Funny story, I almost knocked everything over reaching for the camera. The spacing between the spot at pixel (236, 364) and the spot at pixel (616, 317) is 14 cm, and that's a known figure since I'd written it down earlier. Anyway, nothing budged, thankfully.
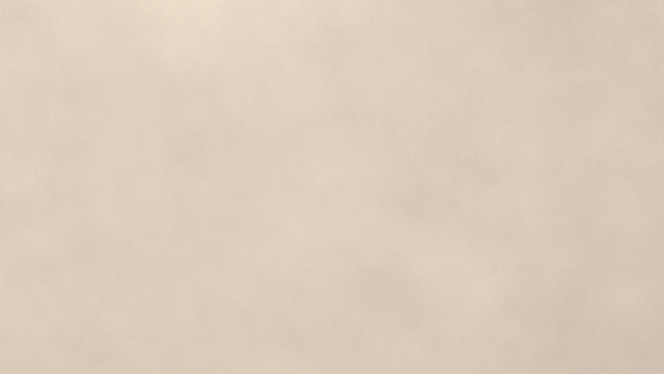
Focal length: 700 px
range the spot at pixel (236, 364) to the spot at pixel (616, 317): 14 cm.
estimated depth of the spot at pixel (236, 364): 27 cm.
